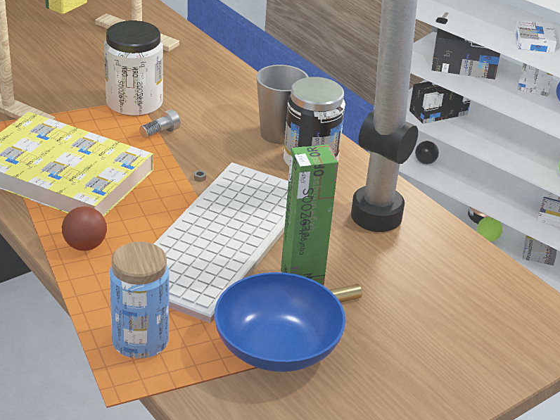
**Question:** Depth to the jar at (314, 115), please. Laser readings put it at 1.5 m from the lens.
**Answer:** 1.5 m

